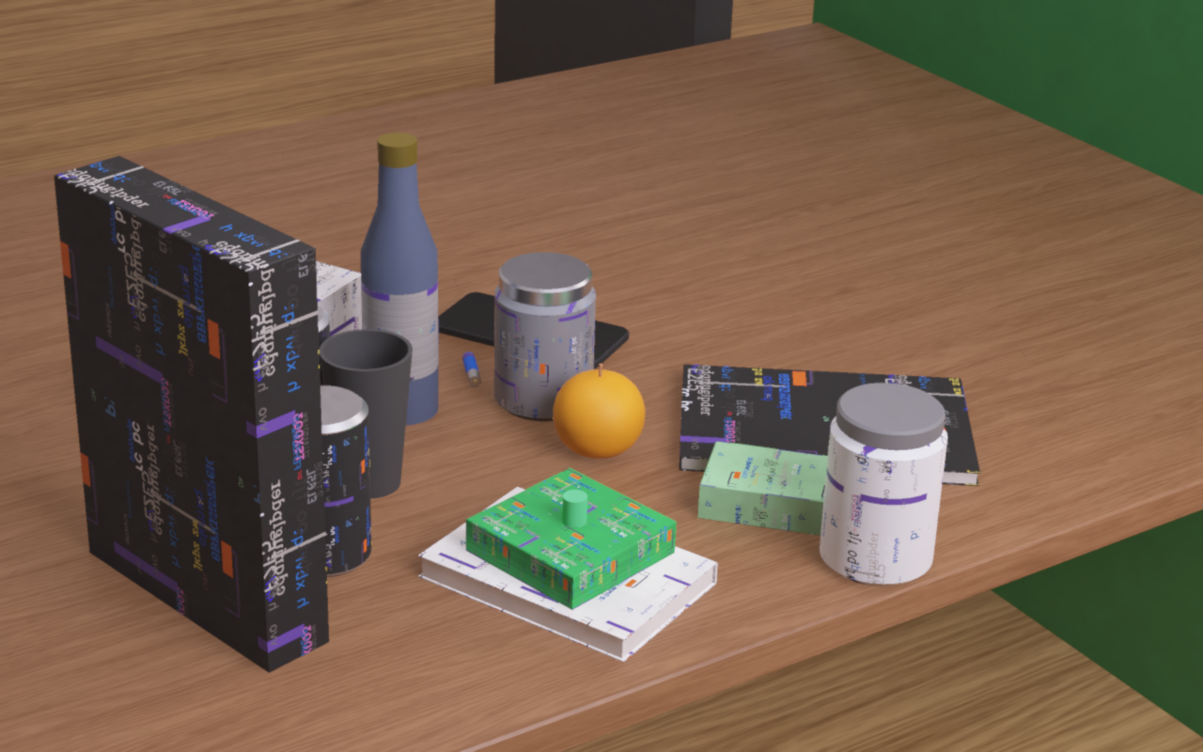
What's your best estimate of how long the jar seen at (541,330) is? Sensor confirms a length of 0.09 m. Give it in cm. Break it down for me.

Real size = 9.0 cm (your figure)
There's nothing to calculate: the length is 9.0 cm.
